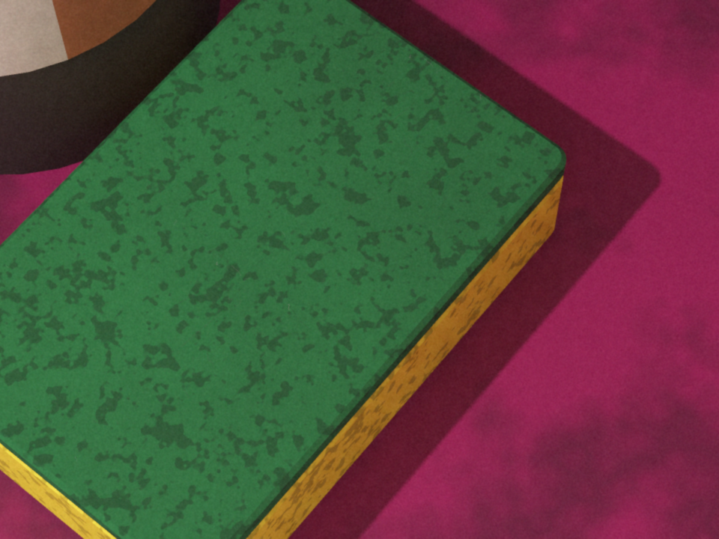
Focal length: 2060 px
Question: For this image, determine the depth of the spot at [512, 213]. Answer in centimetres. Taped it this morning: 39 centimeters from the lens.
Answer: The camera is 39 cm from the spot at [512, 213].

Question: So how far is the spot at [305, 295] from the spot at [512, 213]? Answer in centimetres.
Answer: I get 4.2 cm.

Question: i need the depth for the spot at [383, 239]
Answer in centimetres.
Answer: 38.8 cm.

